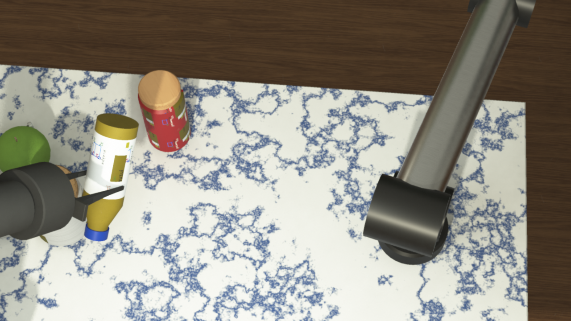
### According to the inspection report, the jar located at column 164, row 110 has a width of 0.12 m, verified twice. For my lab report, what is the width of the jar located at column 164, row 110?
0.12 m

